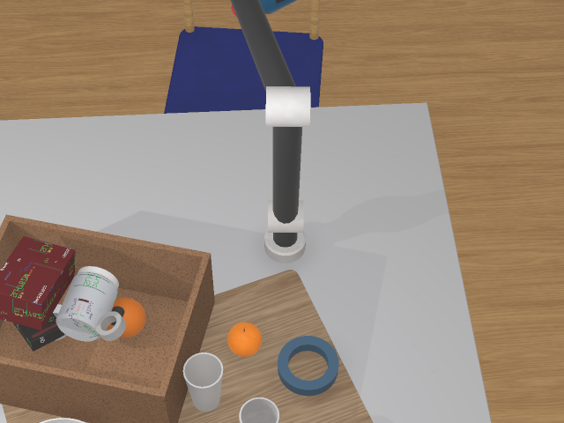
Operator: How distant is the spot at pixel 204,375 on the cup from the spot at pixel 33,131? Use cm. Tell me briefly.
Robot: Somewhere around 76 centimeters.
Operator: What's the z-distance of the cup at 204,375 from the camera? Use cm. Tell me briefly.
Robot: That's 187 centimeters.
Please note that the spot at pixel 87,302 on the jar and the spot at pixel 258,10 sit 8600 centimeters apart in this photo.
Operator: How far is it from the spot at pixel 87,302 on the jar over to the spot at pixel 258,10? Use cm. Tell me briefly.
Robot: 8600 centimeters can't be right. It looks like about 61 centimeters.
